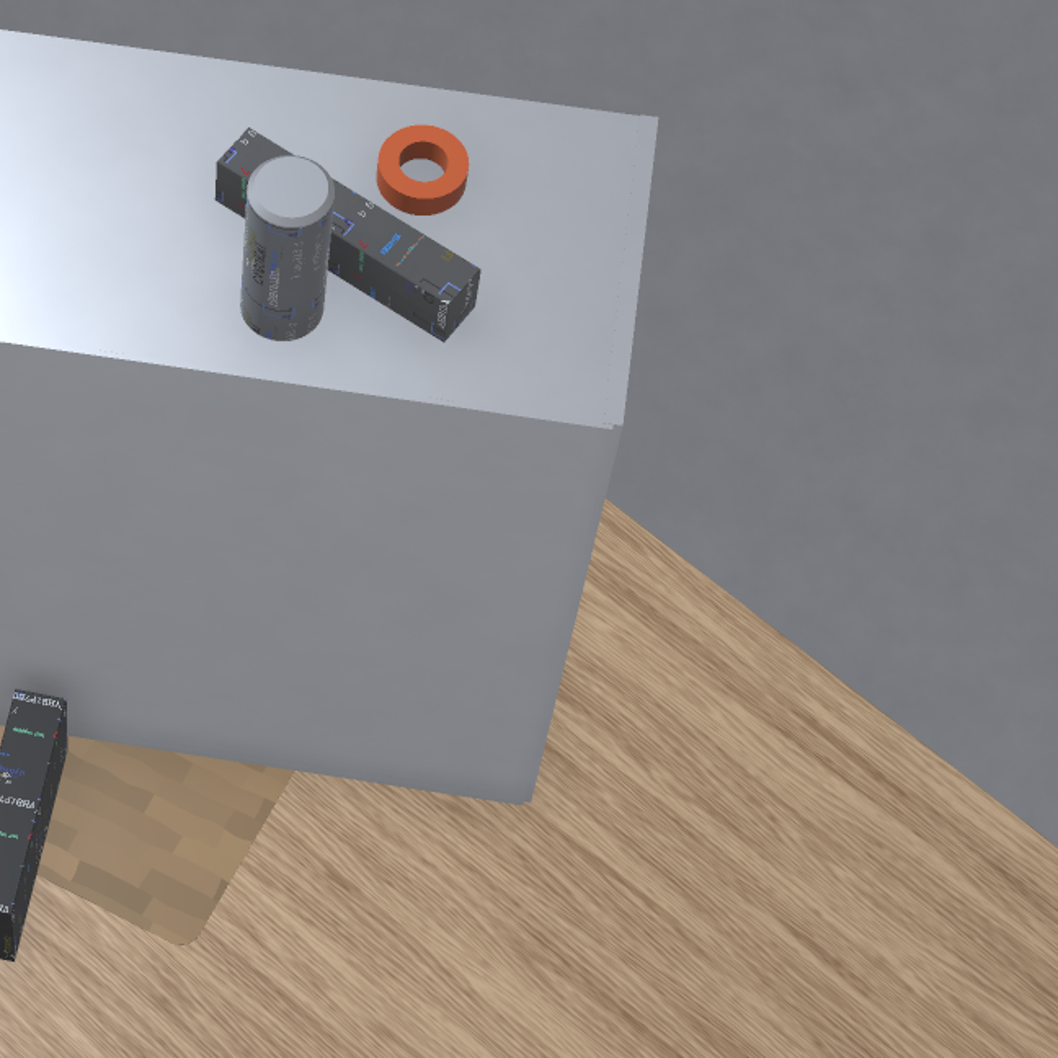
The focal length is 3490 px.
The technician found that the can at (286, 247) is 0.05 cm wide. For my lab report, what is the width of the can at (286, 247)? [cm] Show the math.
0.05 cm can't be right, so I'll go by the picture.
Depth ≈ 212.9 cm
Opposite edges: (243, 245), (329, 251)
Span in pixels = √((329 − 243)² + (251 − 245)²) = 86 px
Real span = depth × span in pixels ÷ focal length = 212.9 × 86 ÷ 3490 = 5.2 cm
